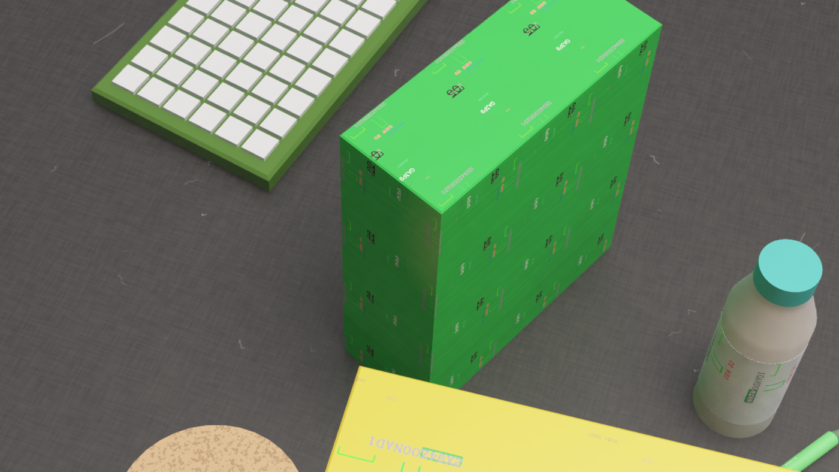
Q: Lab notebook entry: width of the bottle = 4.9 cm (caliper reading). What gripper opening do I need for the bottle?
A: 4.9 cm
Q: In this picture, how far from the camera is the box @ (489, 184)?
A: 76.8 cm
